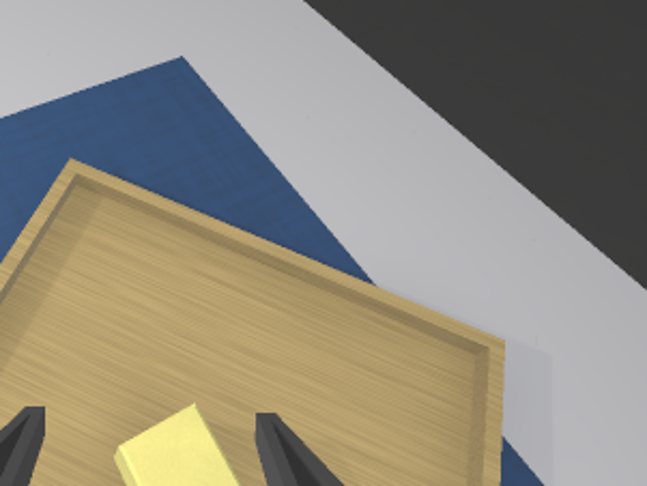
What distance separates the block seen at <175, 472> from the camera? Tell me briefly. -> About 0.175 m.
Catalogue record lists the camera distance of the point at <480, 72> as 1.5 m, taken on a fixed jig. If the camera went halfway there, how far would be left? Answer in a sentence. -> That would be 0.75 m.
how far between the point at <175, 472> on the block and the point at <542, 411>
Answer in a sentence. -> I get 0.173 m.
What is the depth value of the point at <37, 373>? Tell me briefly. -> 0.193 m from the camera.
